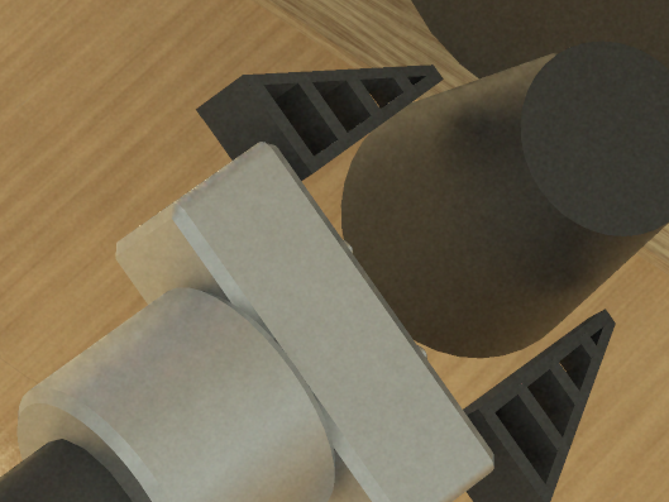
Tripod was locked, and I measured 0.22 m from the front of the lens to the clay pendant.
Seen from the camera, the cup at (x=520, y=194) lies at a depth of 1.4 m.
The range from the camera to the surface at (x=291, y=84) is 1.4 m.
